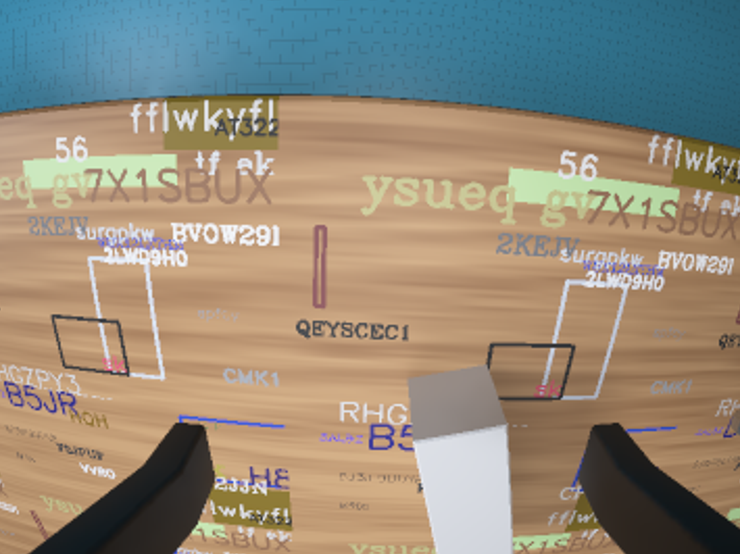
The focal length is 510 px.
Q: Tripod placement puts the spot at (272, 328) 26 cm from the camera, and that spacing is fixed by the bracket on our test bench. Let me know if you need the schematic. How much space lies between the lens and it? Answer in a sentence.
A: The camera is 26 cm from the spot at (272, 328).
